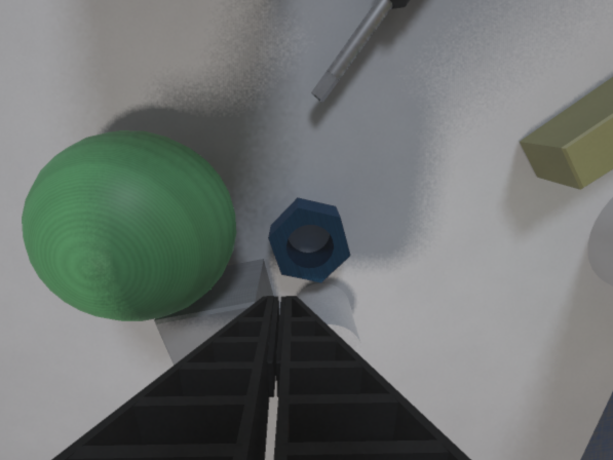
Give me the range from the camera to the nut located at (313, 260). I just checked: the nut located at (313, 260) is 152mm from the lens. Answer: 152mm from the camera.
